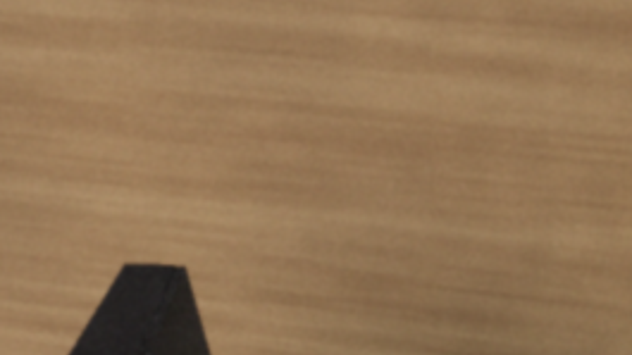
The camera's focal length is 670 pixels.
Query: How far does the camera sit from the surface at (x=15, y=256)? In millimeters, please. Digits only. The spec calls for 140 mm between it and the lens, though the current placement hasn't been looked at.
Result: 228
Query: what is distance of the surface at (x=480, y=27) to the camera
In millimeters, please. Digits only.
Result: 157
